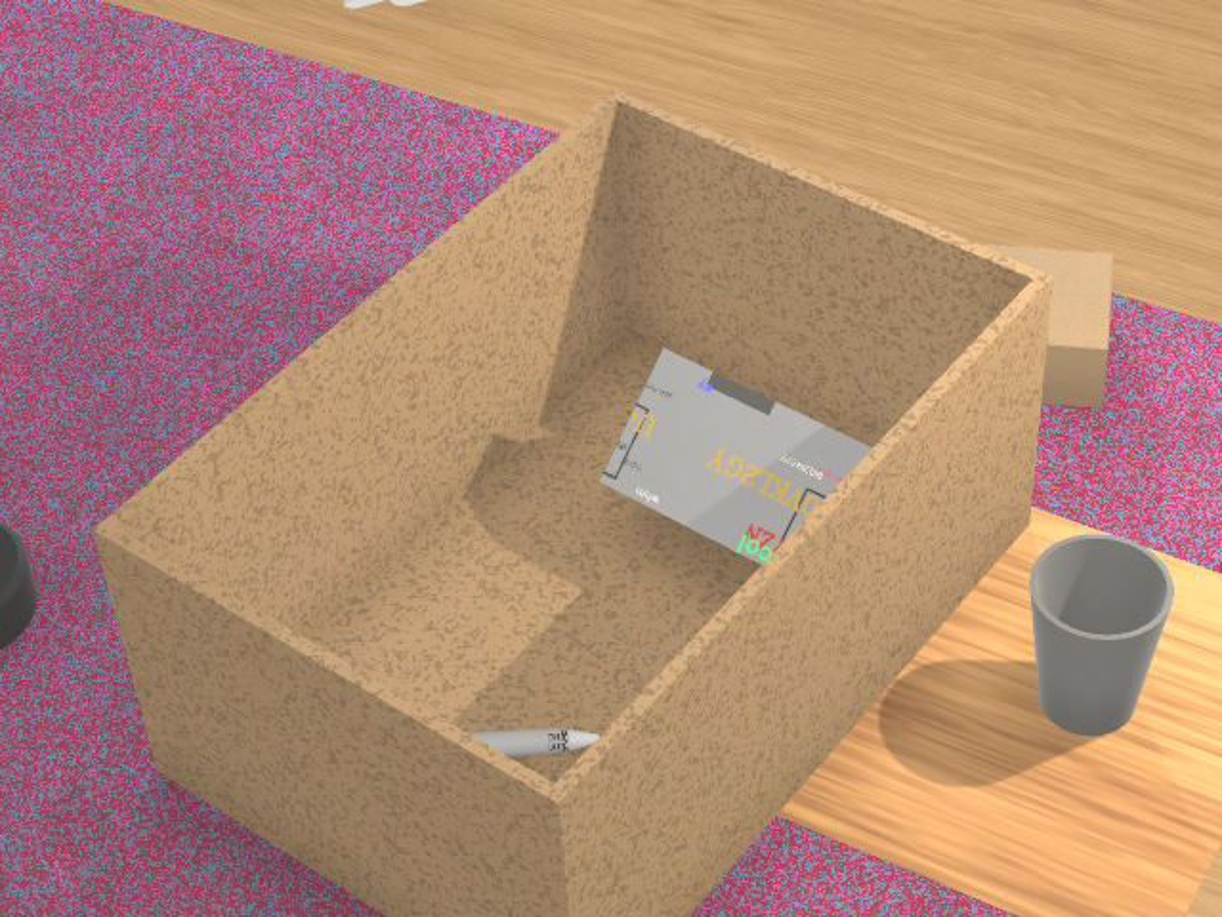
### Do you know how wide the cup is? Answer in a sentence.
The width across the cup works out to 6 cm.

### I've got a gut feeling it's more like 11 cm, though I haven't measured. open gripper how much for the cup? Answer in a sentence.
The cup measures 6 cm across.

